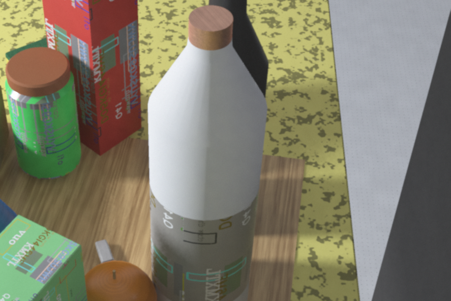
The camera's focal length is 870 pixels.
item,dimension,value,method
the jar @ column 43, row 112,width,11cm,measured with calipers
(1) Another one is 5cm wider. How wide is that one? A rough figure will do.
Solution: 16cm
